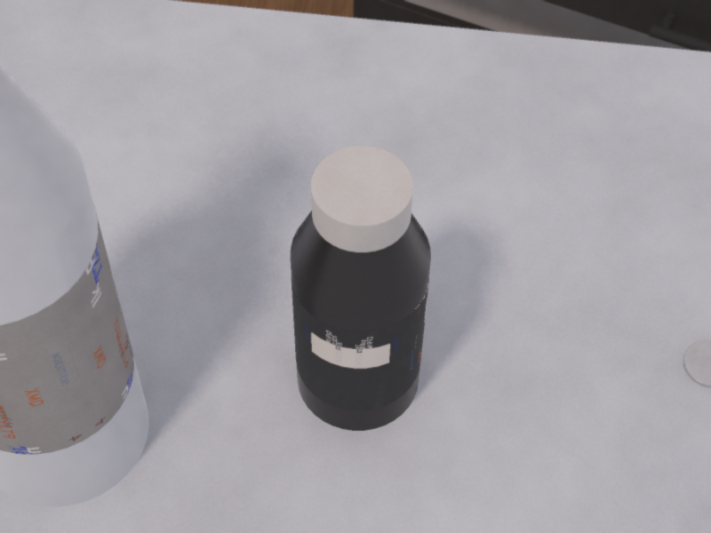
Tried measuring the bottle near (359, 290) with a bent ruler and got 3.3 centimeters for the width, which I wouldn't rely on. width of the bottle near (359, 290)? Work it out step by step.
Depth ≈ 39.5 cm
Edges: (291, 288), (427, 288)
Span in pixels = 427 − 291 = 136 px
Focal length ≈ 1260 px
Physical span = depth × span in pixels ÷ focal length = 39.5 × 136 ÷ 1260 = 4.3 cm
